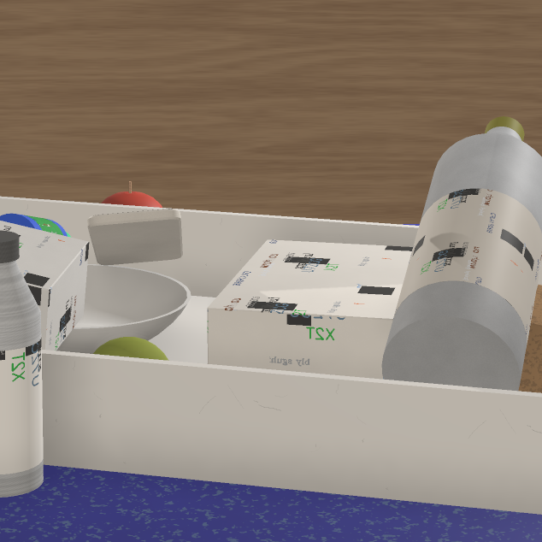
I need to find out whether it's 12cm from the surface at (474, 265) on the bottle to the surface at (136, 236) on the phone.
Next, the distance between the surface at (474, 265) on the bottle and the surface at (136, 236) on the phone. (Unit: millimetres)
316 mm.
